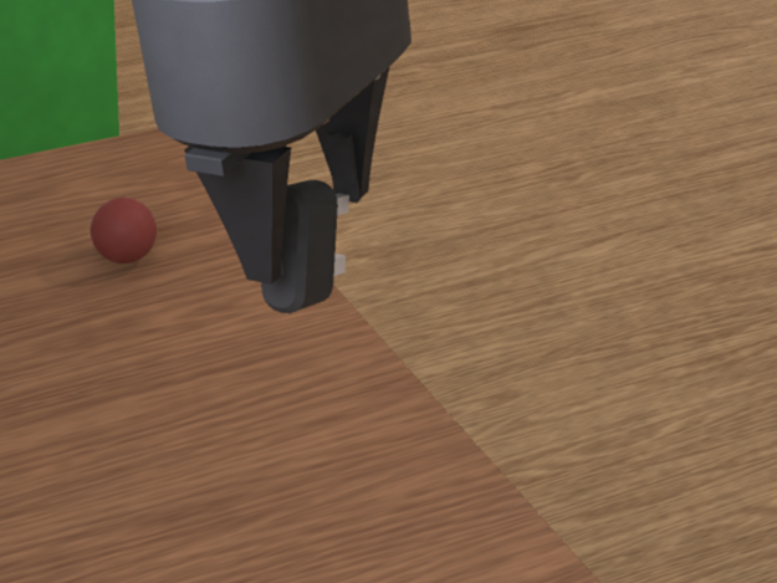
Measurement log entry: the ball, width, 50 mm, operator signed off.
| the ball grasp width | 50 mm. |
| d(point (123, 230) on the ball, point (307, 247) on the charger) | 647 mm. |
